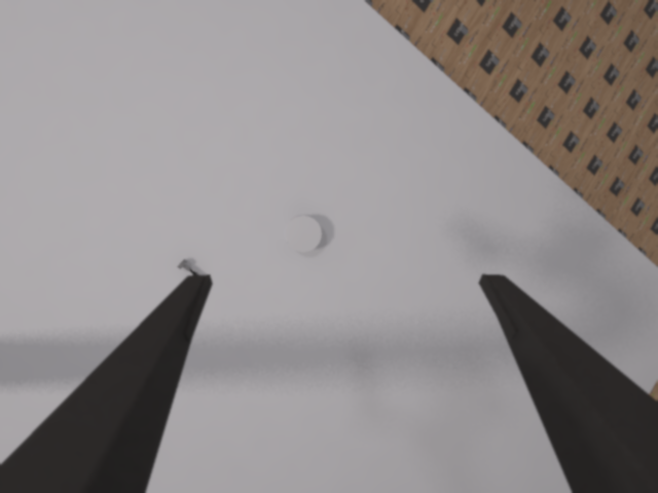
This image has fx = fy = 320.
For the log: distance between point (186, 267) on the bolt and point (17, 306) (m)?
0.171
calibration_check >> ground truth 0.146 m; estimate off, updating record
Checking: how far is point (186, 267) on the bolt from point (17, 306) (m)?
0.146
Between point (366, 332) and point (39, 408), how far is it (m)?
0.328
